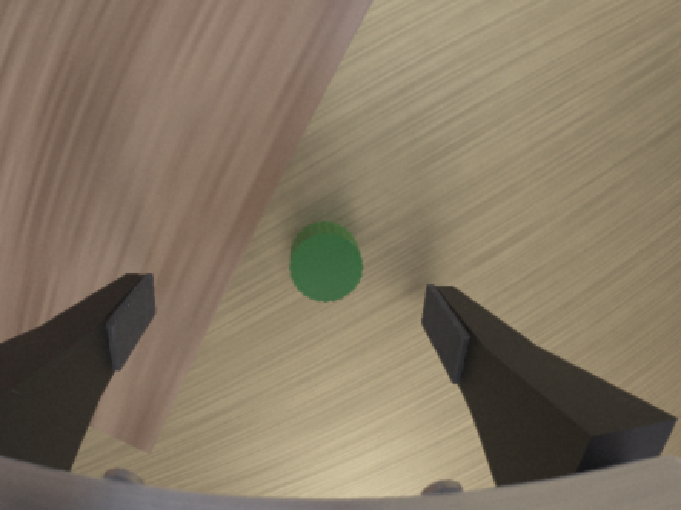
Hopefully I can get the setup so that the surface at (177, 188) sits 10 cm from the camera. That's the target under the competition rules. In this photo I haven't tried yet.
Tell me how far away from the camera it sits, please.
around 11.8 cm
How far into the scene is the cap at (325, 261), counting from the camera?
around 11.8 cm
